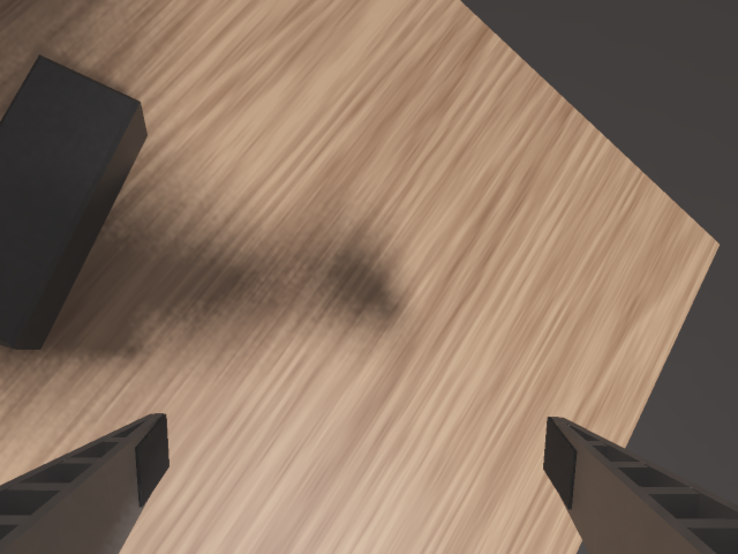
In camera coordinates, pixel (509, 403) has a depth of 19 centimeters.
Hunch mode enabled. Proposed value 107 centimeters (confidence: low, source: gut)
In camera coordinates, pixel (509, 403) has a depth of 19 centimeters.
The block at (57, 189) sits 13 centimeters from the camera.
